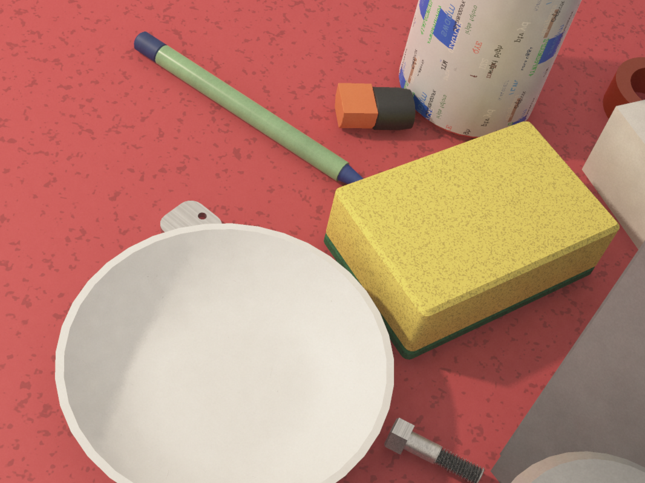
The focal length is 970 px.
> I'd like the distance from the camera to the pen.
18.4 inches
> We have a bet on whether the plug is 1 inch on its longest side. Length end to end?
1.6 inches
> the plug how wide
0.8 inches
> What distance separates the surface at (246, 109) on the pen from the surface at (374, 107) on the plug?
2.4 inches
